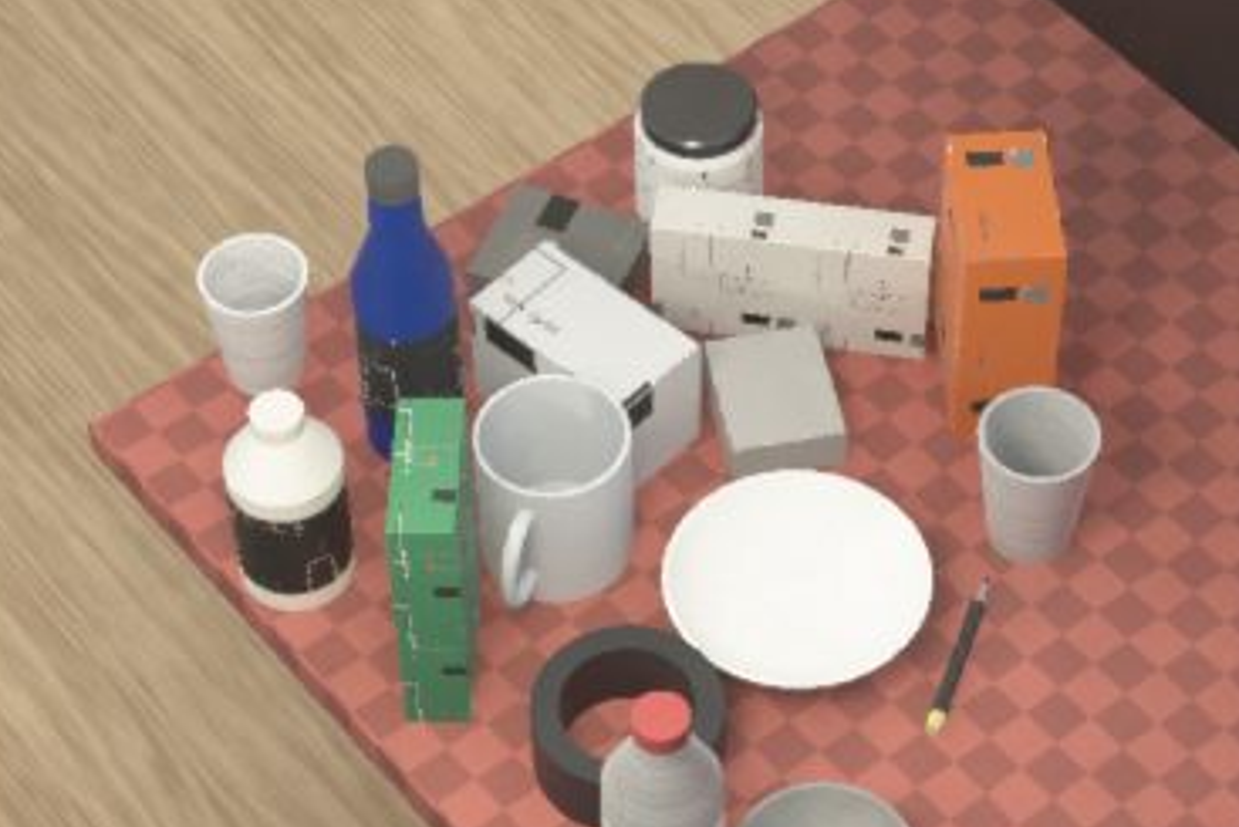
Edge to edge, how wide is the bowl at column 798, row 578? About 0.5 feet
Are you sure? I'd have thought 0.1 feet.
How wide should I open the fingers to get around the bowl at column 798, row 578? About 0.5 feet
